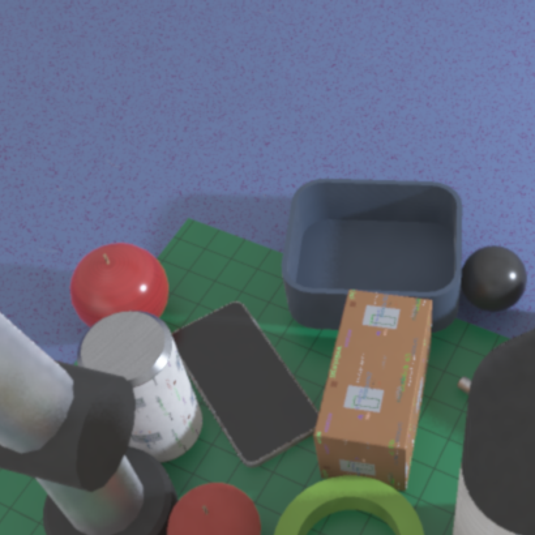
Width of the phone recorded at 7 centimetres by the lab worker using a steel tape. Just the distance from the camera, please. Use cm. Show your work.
Actual span = 7.0 cm, as given
Endpoints: (208, 405), (281, 359)
Apparent span = √((281 − 208)² + (405 − 359)²) = 86 px
Focal length ≈ 910 px
Depth = focal length × actual span ÷ apparent span = 910 × 7.0 ÷ 86 = 74.1 cm
